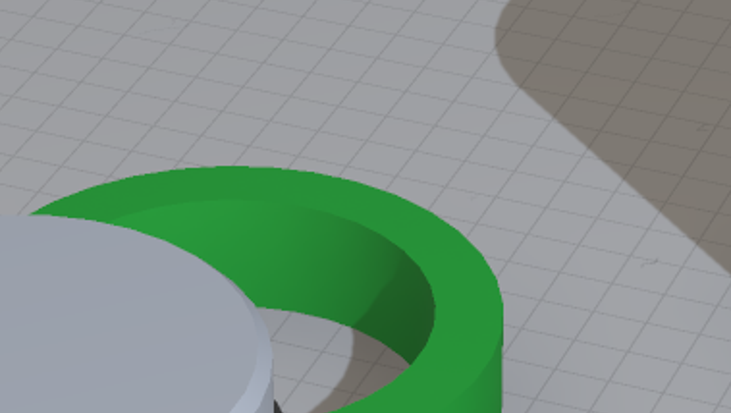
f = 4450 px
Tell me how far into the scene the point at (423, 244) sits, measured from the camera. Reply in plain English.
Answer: The distance from the camera to the point at (423, 244) is 82.4 centimeters.
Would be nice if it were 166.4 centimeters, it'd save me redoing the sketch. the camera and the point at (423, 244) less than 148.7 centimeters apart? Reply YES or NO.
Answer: YES
